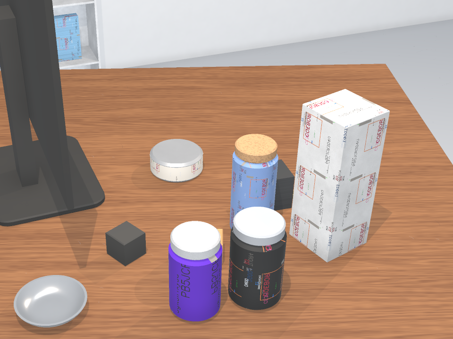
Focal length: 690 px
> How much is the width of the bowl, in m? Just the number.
0.088
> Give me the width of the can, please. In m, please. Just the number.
0.082
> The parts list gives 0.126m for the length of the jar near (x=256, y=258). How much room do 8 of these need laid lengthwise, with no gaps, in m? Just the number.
1.008
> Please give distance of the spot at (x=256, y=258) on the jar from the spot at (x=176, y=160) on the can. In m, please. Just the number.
0.316
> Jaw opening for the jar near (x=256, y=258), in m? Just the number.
0.064
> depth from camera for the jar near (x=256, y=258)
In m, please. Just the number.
0.8
